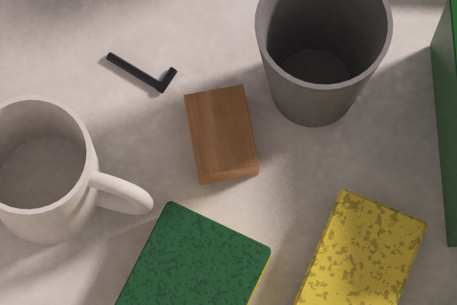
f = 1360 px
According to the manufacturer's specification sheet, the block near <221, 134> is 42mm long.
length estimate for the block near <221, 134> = 42mm
